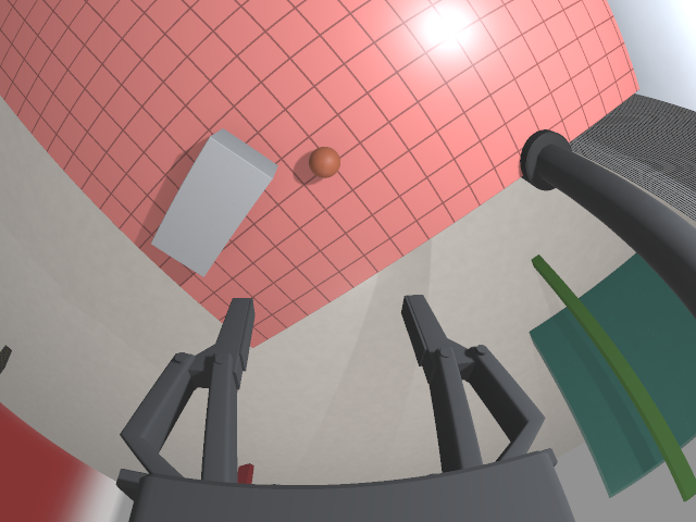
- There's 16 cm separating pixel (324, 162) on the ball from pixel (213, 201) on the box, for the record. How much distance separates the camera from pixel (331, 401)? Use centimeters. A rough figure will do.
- 231 cm.
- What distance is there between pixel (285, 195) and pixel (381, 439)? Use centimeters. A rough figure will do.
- 273 cm.
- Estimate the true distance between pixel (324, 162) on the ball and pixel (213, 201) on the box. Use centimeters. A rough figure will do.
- 16 cm.
